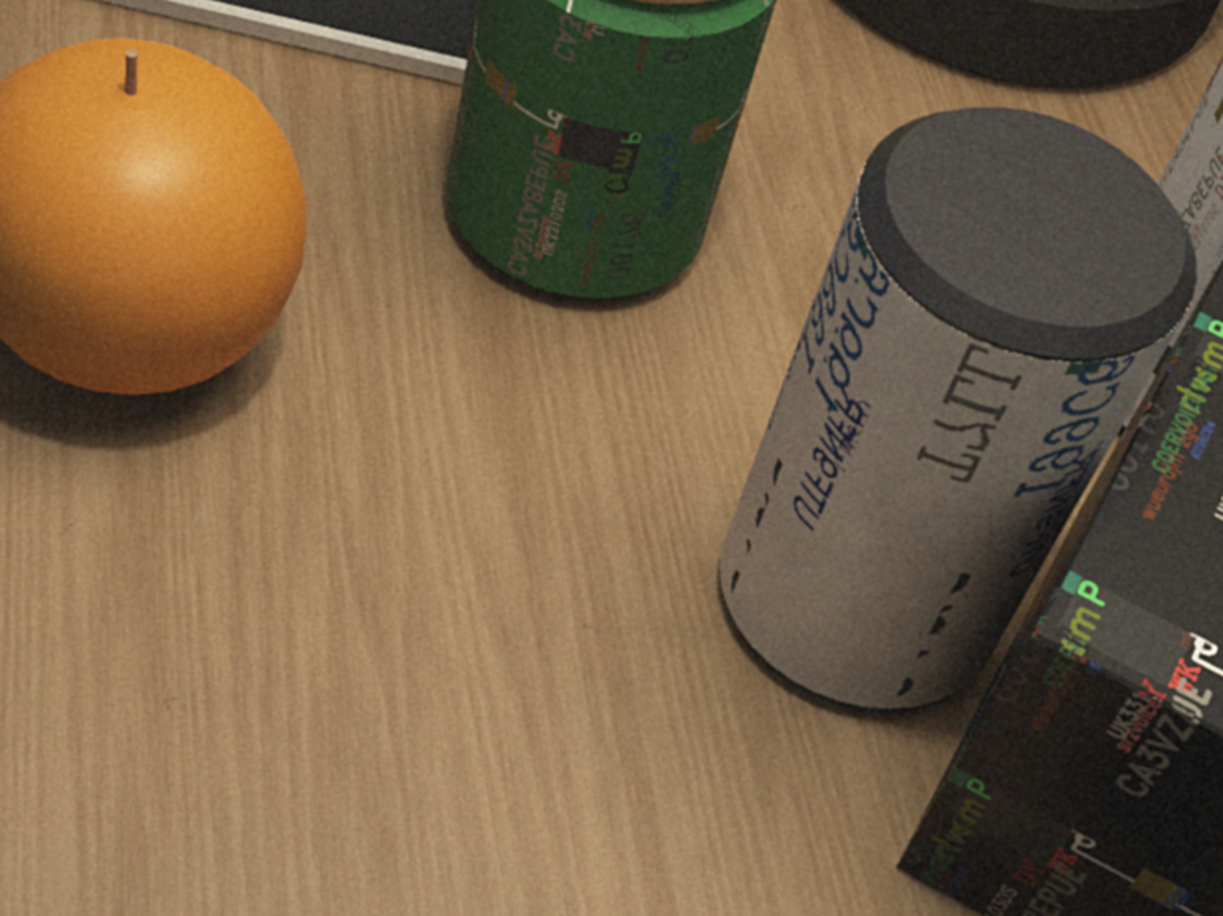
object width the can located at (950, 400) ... 63 mm
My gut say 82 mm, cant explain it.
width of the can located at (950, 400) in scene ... 63 mm
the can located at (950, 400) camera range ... 403 mm
